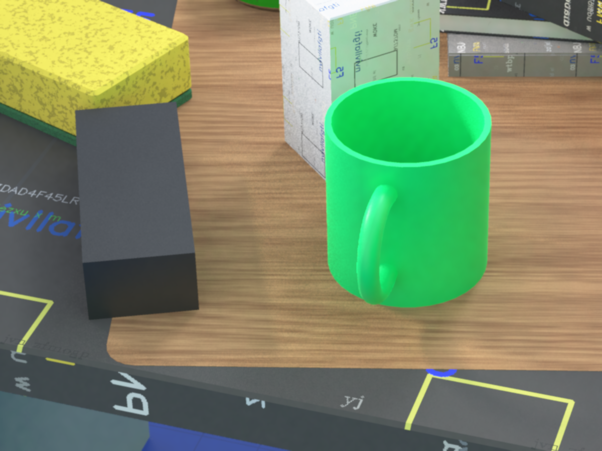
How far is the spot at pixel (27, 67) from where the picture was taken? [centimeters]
105.8 centimetres
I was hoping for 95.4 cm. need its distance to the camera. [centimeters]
105.8 centimetres
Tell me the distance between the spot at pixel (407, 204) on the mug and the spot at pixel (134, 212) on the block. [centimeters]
13.2 centimetres
